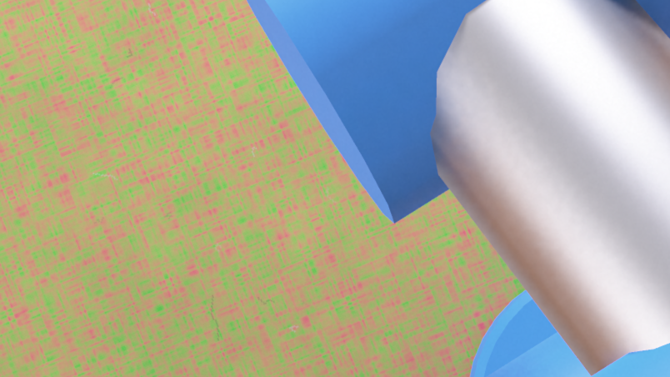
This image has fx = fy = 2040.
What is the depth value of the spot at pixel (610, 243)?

about 20.9 inches

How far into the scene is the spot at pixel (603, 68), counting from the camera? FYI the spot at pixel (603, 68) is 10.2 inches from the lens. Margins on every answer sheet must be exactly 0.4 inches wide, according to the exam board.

10.2 inches

